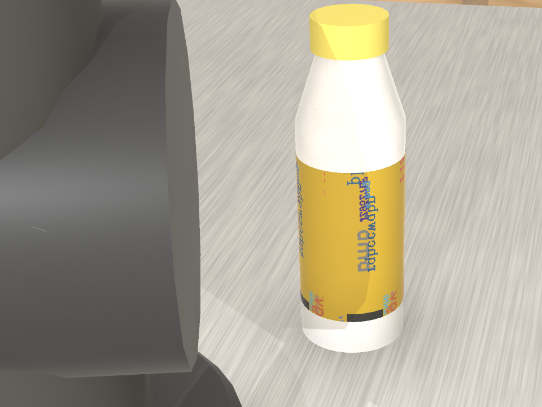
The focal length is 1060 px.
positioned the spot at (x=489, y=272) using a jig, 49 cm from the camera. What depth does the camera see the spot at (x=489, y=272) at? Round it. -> Based on your figure, 49 cm.
